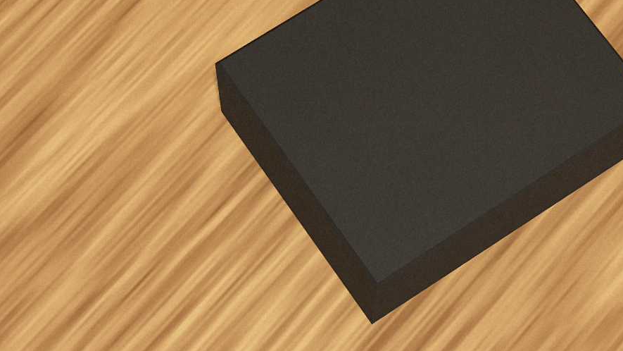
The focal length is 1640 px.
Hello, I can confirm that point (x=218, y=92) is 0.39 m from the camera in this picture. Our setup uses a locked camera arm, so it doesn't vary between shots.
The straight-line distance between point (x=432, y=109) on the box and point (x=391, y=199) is 0.02 m.
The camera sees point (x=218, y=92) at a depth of 0.39 m.
